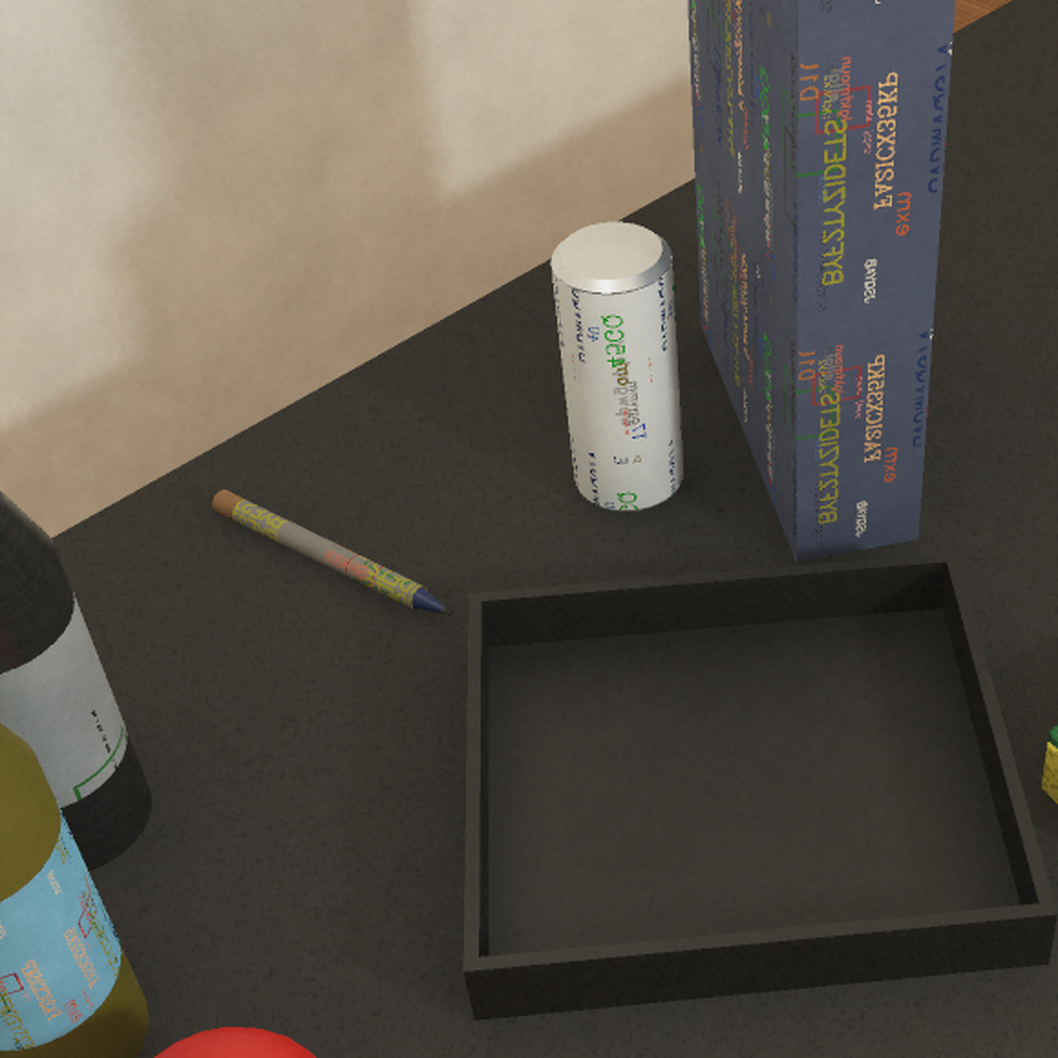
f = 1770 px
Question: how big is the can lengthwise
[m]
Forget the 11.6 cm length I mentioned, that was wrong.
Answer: 0.138

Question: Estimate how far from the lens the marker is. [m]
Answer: 0.819

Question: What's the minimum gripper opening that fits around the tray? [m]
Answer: 0.212

